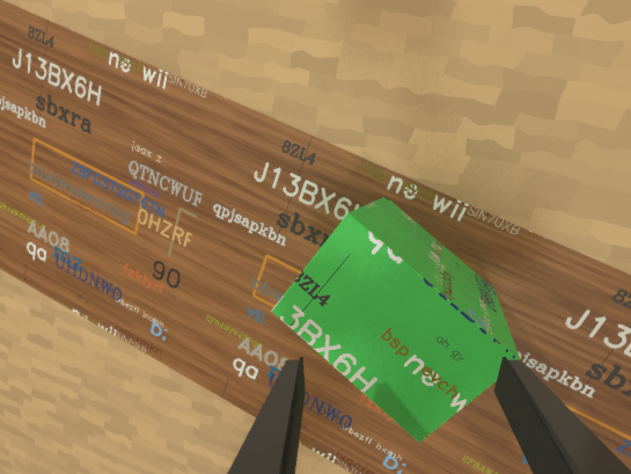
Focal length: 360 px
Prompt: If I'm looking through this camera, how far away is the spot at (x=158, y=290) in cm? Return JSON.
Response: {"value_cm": 32.5}

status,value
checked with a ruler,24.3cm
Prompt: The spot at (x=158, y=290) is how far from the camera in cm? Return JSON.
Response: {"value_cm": 24.3}

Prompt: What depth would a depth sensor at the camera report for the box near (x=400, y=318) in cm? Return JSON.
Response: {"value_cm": 11.4}

